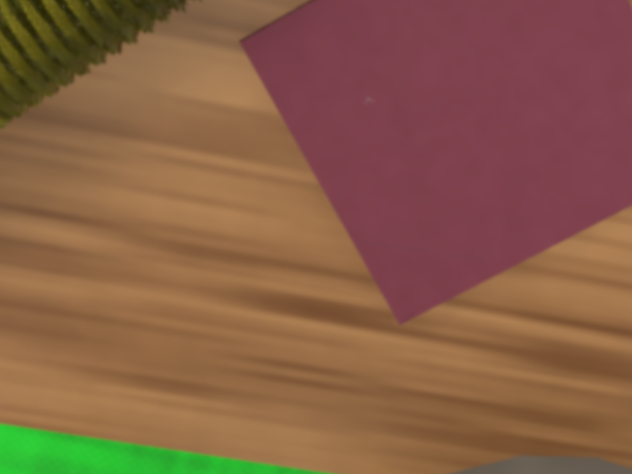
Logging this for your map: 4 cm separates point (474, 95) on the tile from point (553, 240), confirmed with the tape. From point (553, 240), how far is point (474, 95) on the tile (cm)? 4cm.
